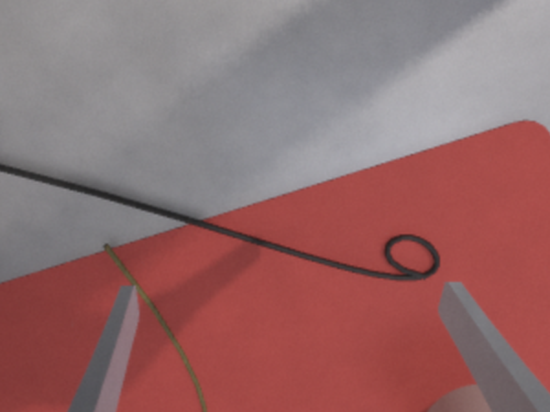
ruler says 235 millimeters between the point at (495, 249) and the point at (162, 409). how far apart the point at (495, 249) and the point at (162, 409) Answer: 235 millimeters
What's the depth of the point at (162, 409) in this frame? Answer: The depth is 303 millimeters.
